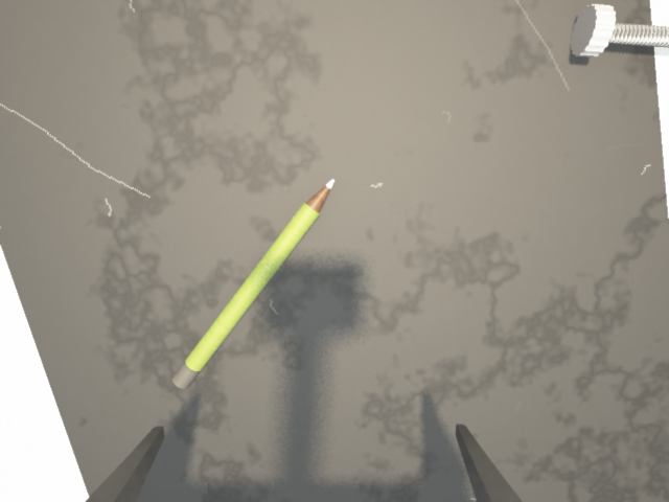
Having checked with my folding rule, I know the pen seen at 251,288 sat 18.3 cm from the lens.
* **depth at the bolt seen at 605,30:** 15.7 cm
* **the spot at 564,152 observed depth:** 18 cm
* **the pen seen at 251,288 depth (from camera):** 18.3 cm
